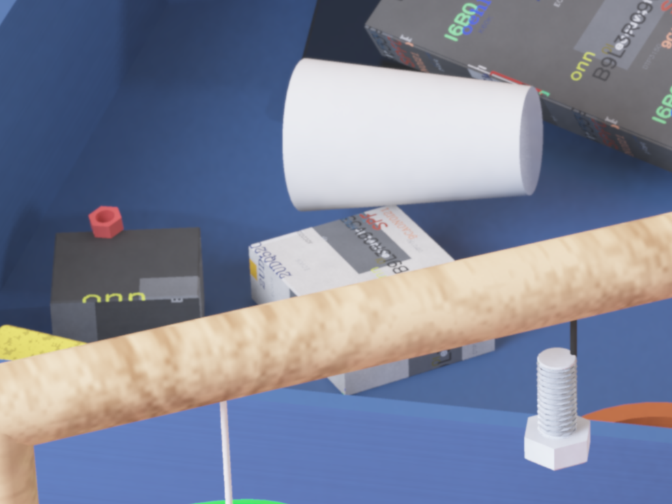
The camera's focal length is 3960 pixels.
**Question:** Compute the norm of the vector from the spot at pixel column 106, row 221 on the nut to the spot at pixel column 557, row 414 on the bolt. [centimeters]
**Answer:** 55.4

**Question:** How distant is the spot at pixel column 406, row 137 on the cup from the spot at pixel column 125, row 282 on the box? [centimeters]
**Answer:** 13.7

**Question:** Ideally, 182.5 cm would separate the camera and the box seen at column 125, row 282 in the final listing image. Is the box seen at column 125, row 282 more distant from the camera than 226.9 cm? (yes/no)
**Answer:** no

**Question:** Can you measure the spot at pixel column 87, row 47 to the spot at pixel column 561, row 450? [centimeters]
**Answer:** 69.3

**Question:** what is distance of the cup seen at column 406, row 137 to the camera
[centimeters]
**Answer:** 169.9

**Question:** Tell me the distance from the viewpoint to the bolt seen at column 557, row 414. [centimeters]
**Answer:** 118.3

